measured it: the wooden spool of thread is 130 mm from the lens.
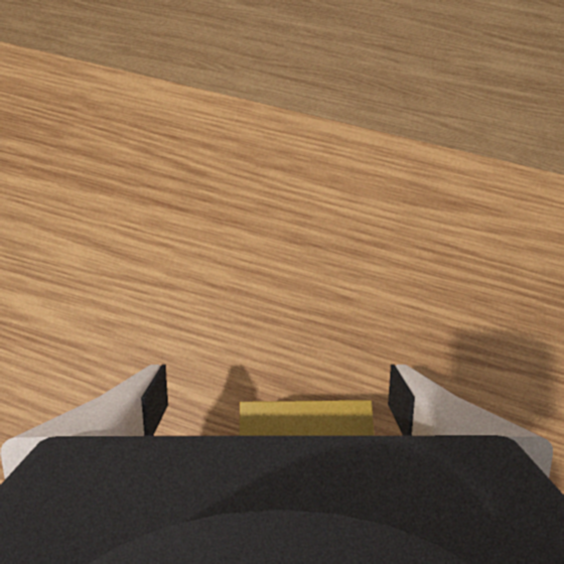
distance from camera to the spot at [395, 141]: 265 mm
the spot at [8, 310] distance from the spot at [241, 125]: 171 mm
